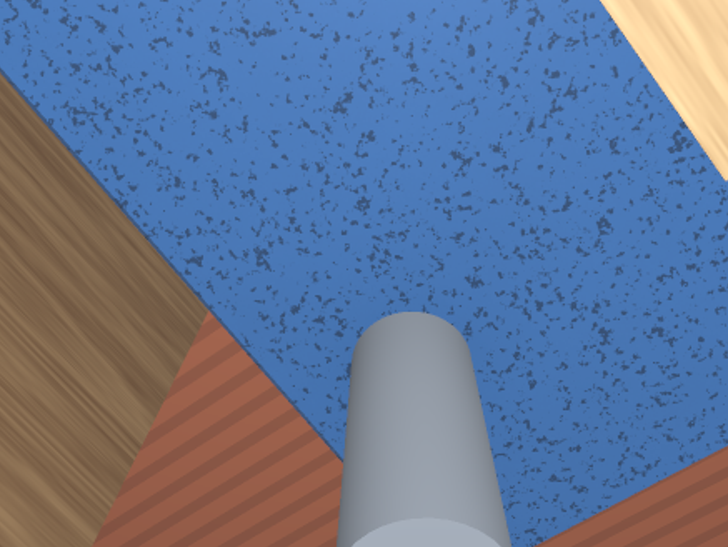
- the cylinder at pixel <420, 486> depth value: 0.132 m
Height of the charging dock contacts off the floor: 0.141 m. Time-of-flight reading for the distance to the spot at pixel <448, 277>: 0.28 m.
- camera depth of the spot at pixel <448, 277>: 0.28 m
